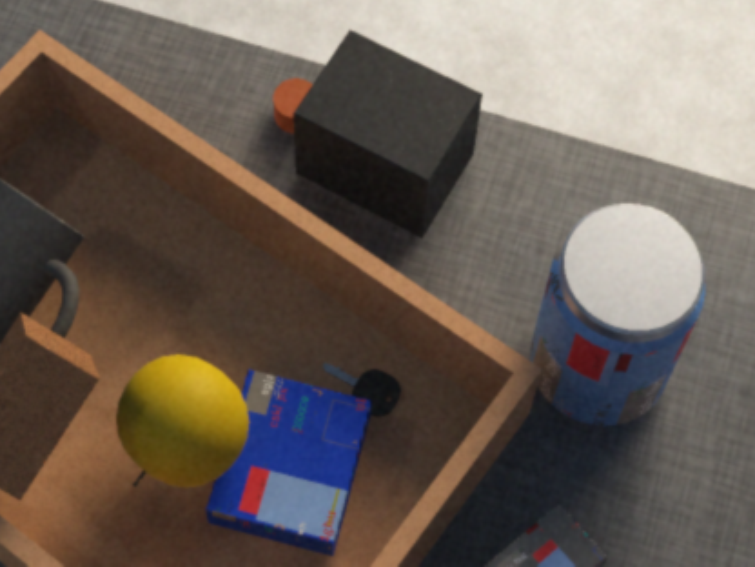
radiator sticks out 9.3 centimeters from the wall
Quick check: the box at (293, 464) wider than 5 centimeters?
Yes
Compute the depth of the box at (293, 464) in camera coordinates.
101 centimeters
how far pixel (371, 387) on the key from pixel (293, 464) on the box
7.7 centimeters
